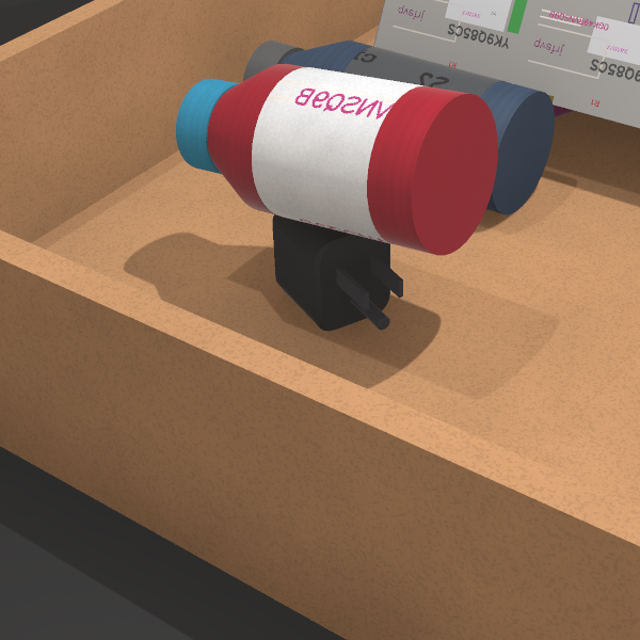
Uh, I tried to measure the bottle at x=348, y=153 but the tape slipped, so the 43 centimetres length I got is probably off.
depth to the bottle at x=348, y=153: 36 centimetres
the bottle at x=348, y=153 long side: 10 centimetres
